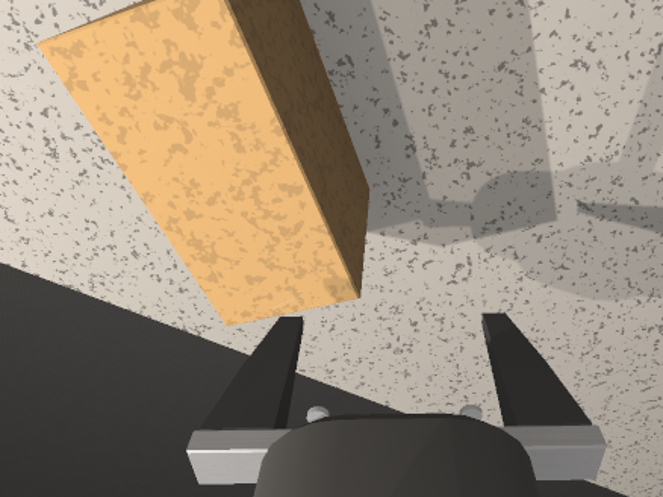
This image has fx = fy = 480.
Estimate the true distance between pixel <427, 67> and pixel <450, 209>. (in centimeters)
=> 8
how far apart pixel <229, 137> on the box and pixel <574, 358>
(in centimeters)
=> 28.1
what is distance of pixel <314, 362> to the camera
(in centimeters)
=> 34.8
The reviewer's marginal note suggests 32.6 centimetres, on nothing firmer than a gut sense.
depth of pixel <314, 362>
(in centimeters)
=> 34.8
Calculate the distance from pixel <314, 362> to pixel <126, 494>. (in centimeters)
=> 216.4
